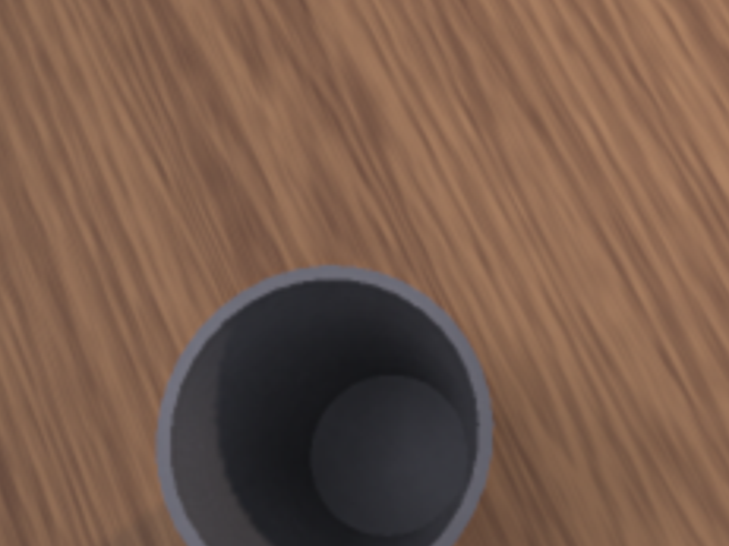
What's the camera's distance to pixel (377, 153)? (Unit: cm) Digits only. 33.3
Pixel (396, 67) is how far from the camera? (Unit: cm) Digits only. 33.8
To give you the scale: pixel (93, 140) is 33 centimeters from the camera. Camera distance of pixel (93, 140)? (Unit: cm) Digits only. 33
